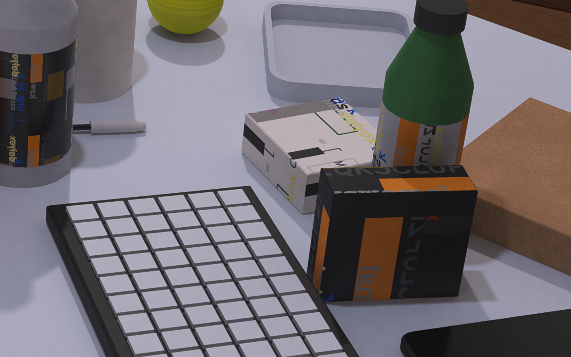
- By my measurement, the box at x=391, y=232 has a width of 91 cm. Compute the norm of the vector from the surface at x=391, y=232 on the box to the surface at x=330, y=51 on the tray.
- It comes to 318 millimetres.
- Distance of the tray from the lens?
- The camera is 1293 millimetres from the tray.
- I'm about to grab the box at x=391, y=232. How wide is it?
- That 91 cm doesn't fit this picture. I'd estimate 91 millimetres.
